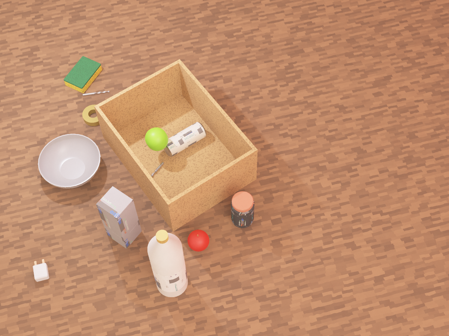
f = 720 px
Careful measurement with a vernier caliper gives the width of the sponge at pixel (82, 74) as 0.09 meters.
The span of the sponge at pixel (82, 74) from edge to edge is 0.09 meters.
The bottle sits 1.97 meters from the camera.
